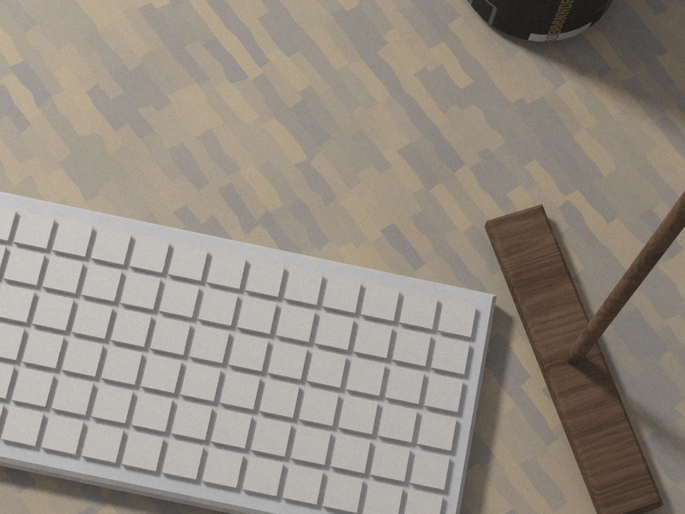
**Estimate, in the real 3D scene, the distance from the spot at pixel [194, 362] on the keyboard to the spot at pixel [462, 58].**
219 millimeters

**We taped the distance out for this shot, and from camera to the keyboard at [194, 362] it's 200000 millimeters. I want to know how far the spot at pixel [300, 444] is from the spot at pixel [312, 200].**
130 millimeters

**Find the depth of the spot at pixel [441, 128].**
856 millimeters

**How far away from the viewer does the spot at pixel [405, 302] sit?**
805 millimeters

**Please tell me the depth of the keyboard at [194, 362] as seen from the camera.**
I think there's been a mix-up: it looks like 791 millimeters, not 200000 millimeters.

